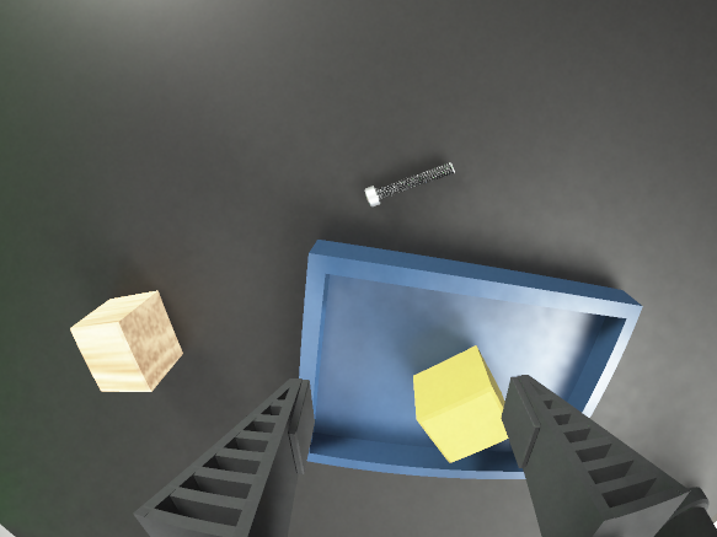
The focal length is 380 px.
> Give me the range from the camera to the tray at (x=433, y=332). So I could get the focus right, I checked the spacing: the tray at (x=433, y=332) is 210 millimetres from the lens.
210 millimetres
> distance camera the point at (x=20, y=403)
295 millimetres
